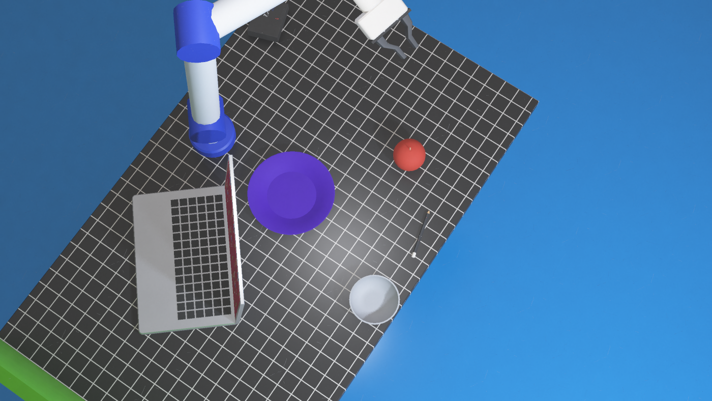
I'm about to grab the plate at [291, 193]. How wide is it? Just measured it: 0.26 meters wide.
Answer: 0.26 meters.
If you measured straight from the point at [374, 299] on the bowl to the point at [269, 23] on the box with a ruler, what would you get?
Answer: About 0.94 meters.
